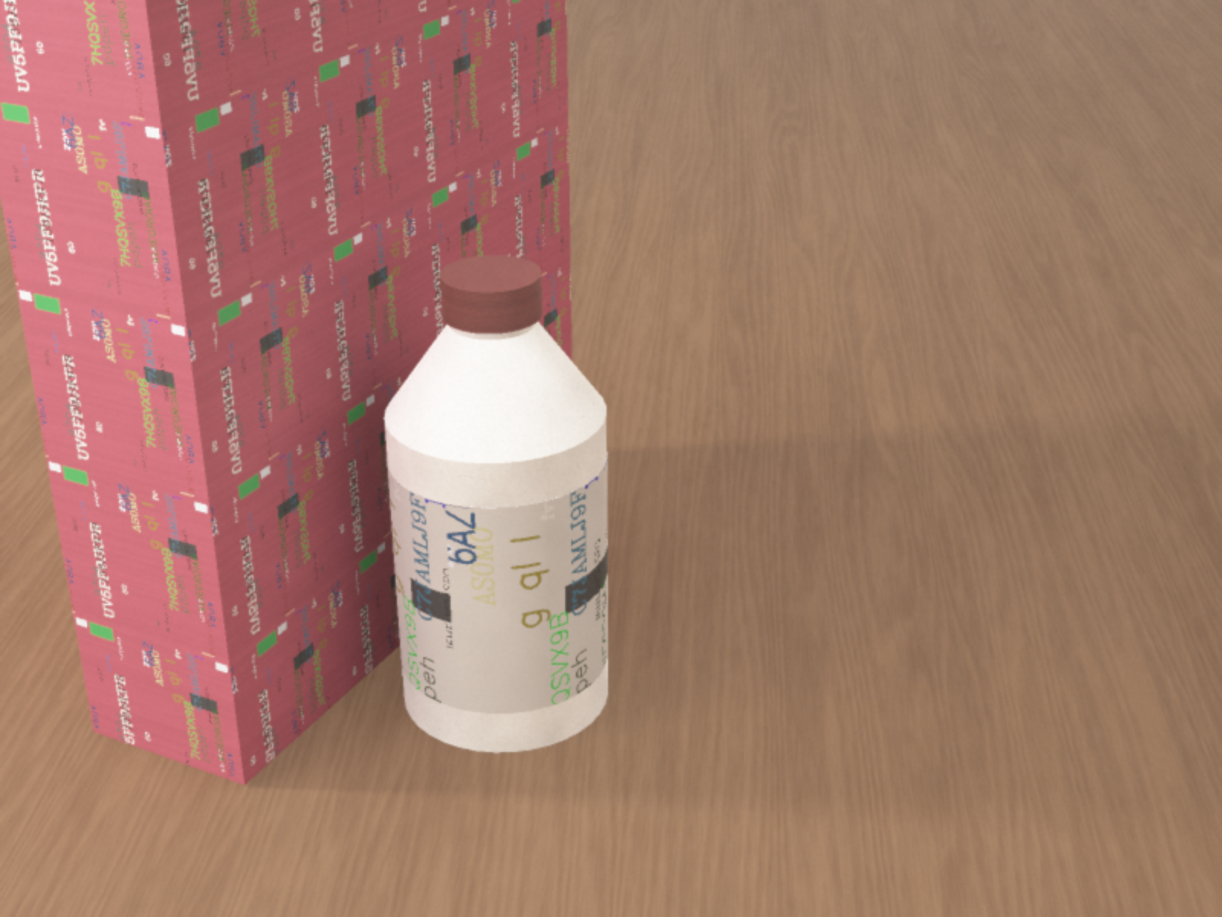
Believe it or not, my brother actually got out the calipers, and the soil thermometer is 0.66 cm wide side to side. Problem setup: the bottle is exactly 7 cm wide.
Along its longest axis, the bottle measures 17 cm.
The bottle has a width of 7 cm.
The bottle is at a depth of 54 cm.
